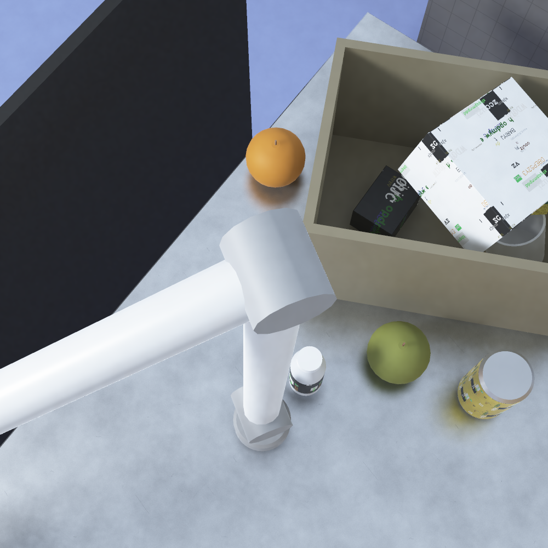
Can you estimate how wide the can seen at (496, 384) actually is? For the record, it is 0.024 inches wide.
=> About 2.5 inches, going by the photo. Is 0.024 inches a typo?
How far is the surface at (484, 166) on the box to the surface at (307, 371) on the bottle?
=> 12.2 inches.
